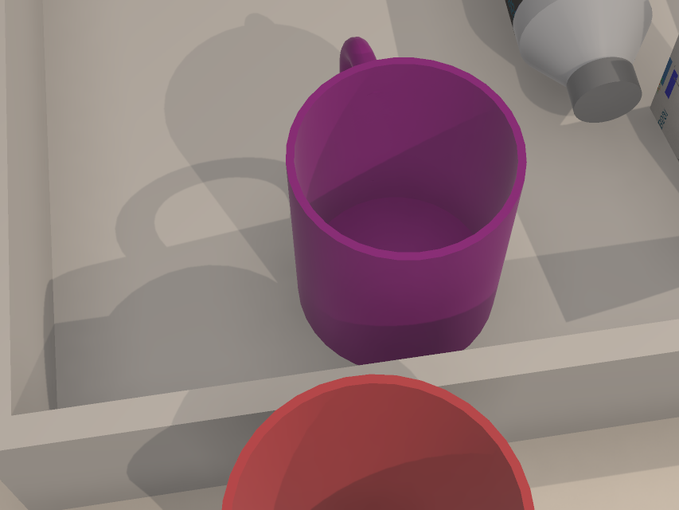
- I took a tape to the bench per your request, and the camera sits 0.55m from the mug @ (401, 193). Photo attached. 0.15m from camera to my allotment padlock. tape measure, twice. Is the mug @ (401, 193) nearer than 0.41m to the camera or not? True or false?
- false
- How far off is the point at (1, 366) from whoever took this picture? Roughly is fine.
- approximately 0.43m
